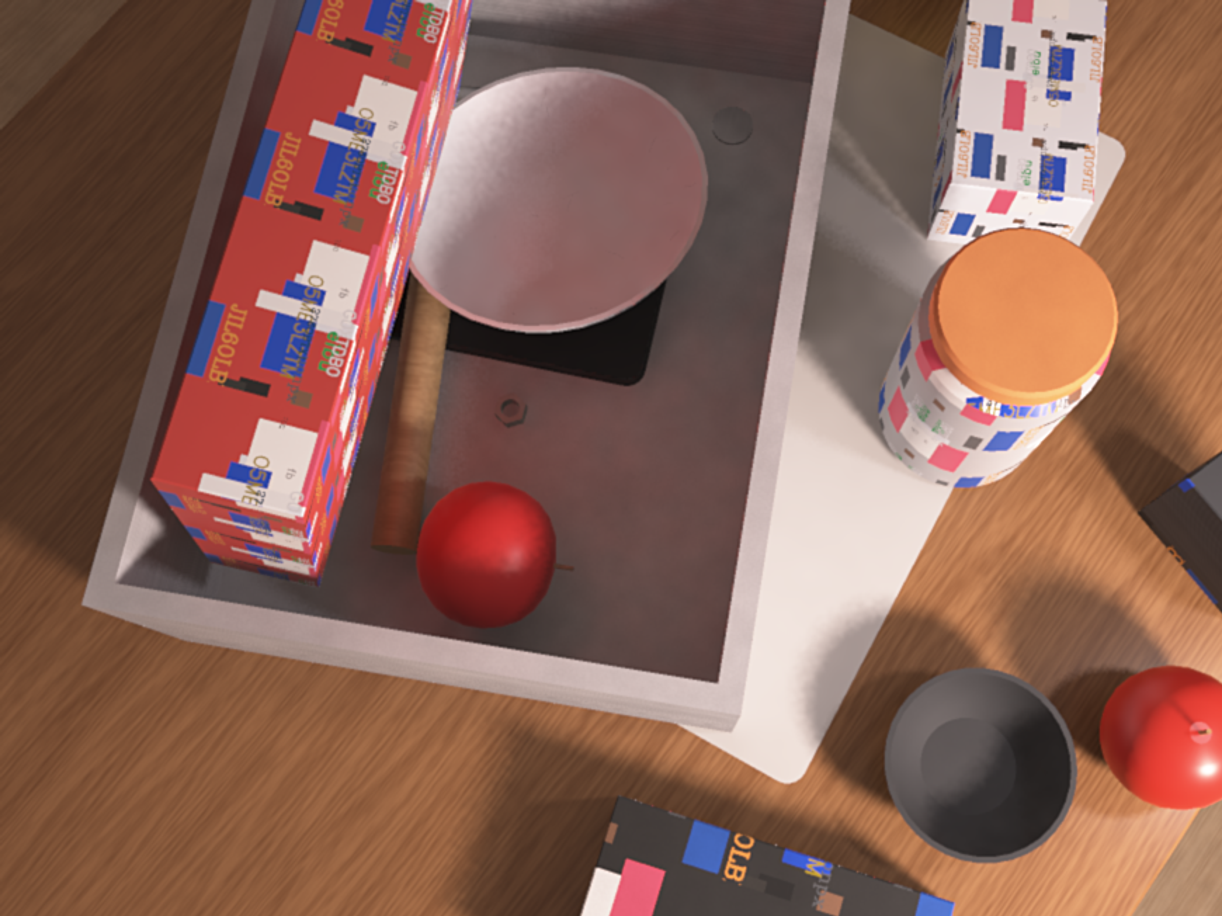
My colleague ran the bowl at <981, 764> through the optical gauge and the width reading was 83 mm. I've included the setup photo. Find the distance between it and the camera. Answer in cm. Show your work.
Actual size ≈ 8.3 cm, as given
Edge pixels: (910, 695), (1050, 835)
Size in pixels = √((1050 - 910)² + (835 - 695)²) = 198 px
Focal length ≈ 1260 px
Distance from the camera = focal length × actual size / size in pixels = 1260 × 8.3 / 198 = 52.8 cm
